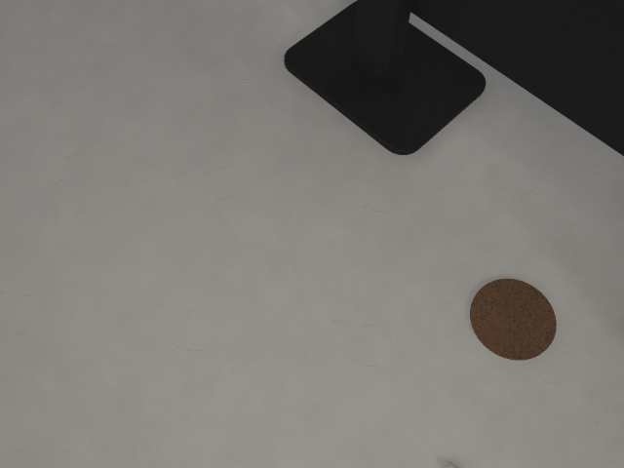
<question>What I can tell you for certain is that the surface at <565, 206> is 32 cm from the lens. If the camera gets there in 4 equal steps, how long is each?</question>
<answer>8 cm.</answer>
